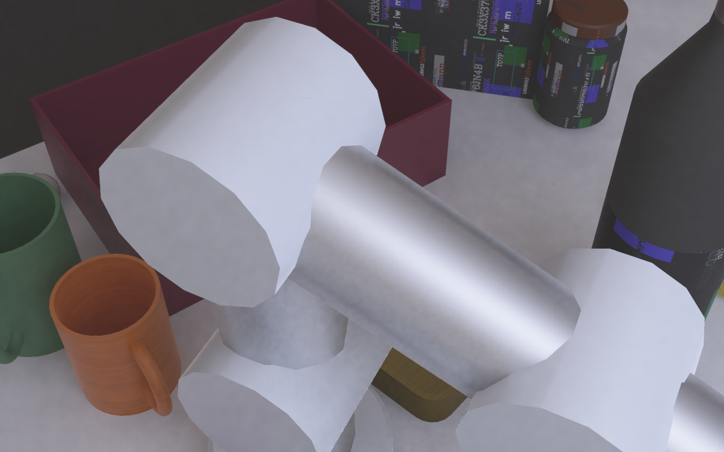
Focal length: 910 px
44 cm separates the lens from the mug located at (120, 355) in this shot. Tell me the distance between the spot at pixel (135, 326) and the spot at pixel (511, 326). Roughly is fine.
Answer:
It comes to 21 cm.
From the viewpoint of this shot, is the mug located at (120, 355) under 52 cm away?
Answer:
Yes
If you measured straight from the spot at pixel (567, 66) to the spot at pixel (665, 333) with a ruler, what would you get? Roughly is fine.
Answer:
It comes to 31 cm.
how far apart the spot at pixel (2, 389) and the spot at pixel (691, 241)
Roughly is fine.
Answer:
36 cm
